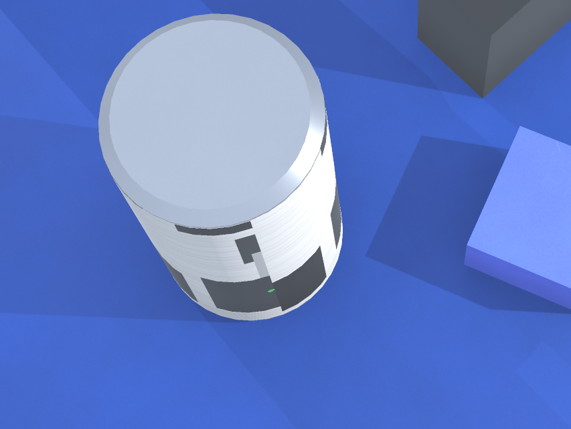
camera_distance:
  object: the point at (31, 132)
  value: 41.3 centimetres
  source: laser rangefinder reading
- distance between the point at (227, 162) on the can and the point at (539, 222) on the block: 10.6 centimetres
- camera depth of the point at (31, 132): 41.3 centimetres
